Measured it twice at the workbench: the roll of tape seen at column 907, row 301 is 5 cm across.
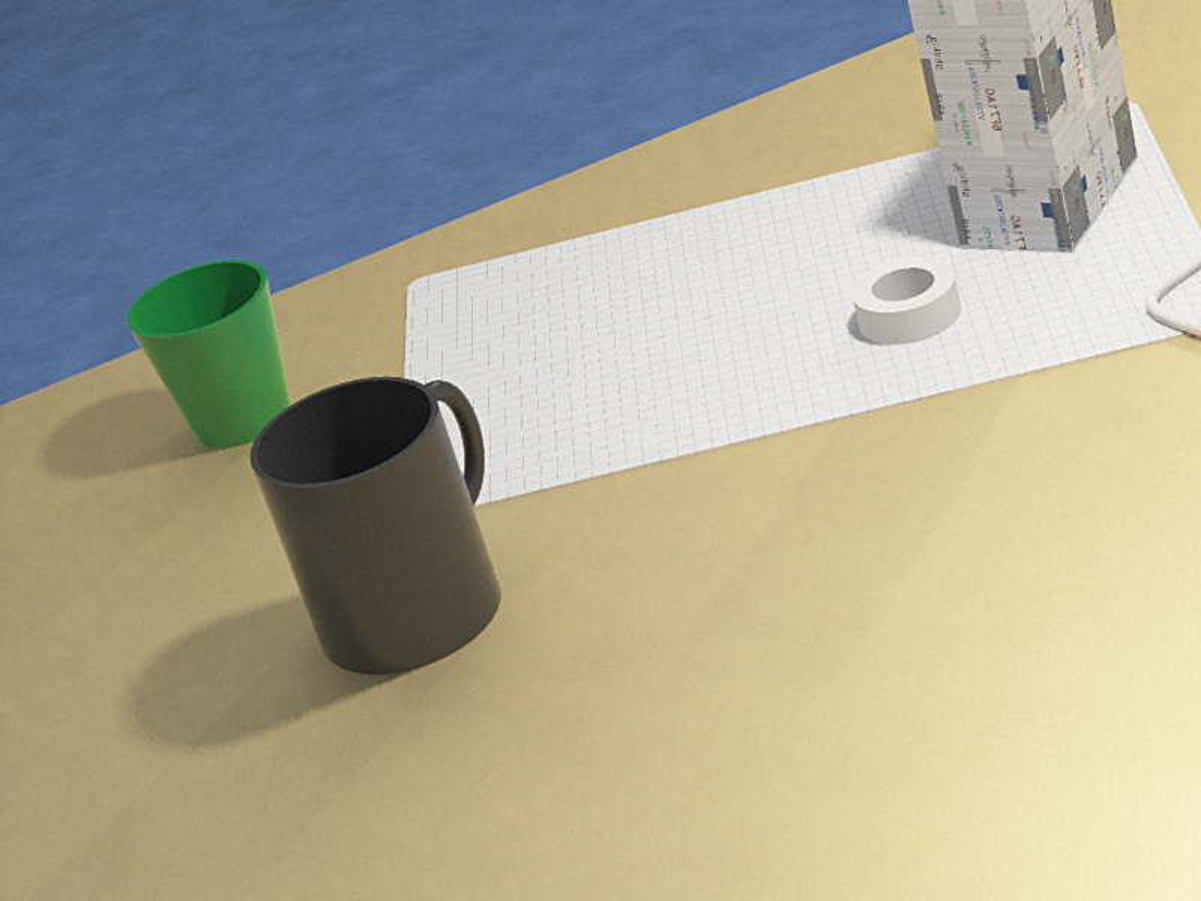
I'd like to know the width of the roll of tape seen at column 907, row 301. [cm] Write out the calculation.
Real span ~ 5.0 cm (as stated)
No estimate is needed, so the answer is 5.0 cm.
